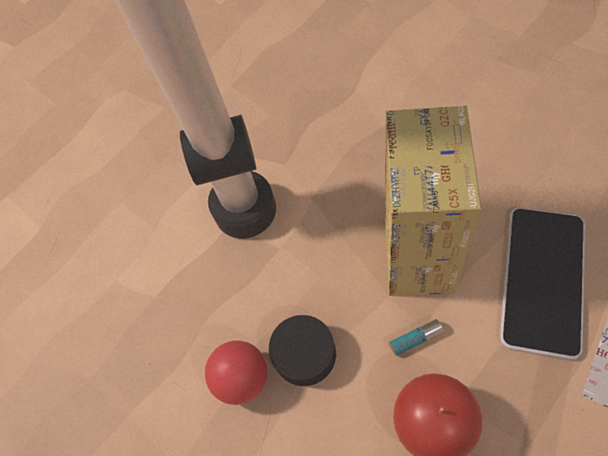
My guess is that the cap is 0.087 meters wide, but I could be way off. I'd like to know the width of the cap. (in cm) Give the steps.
Distance from the camera ≈ 53.2 cm
Opposite edges: (271, 361), (333, 340)
Apparent size = sqrt((333 - 271)^2 + (361 - 340)^2) = 65 px
Focal length ≈ 580 px
Actual size = distance from the camera * apparent size / focal length = 53.2 * 65 / 580 = 6.0 cm
